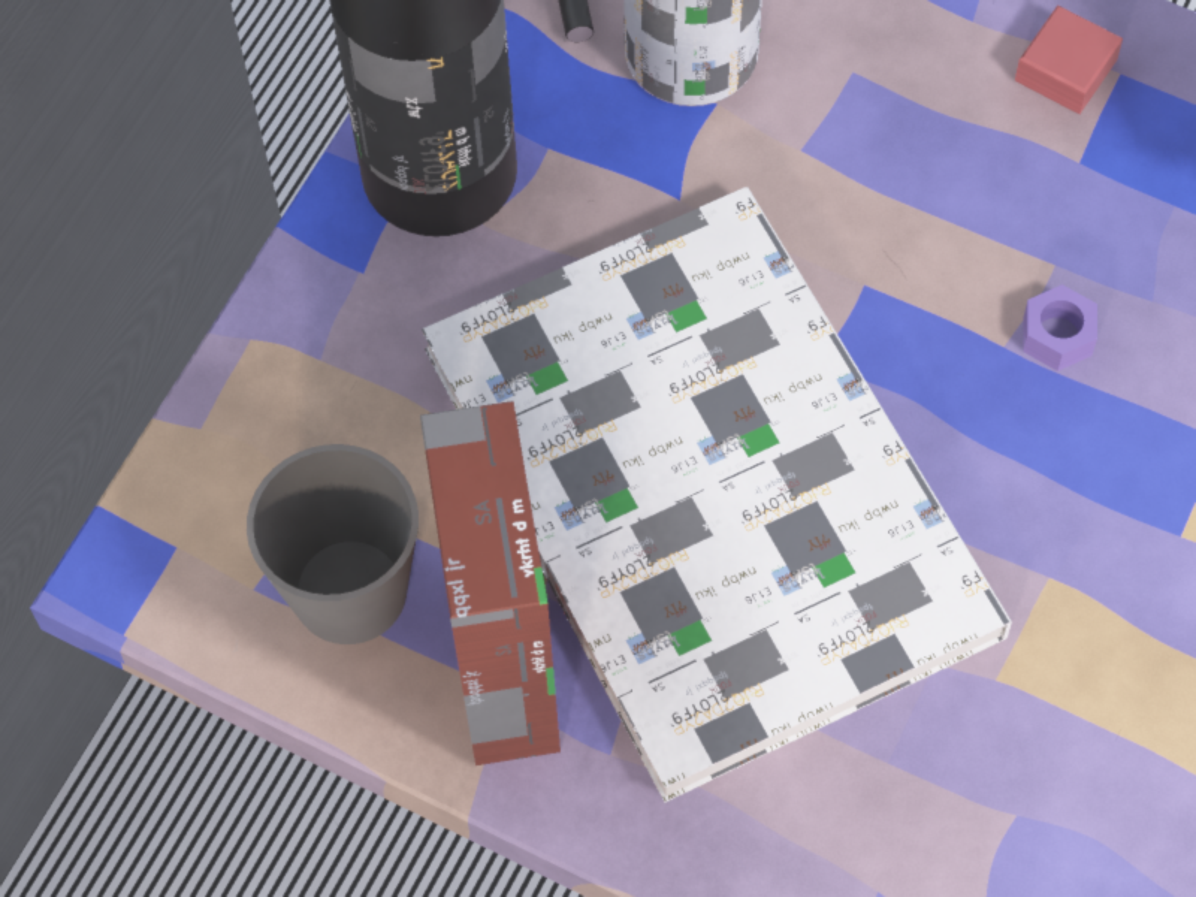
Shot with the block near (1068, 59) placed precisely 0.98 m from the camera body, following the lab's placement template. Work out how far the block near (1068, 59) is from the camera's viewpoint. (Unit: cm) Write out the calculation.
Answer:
Depth = 98.0 cm (from the question)
Answer: 98.0 cm
